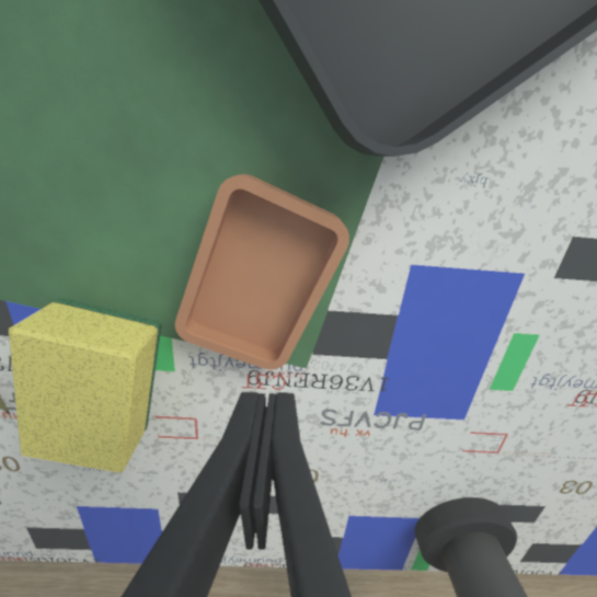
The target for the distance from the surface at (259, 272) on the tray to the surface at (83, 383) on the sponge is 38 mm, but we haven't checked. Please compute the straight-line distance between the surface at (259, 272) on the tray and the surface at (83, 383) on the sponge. 118 mm
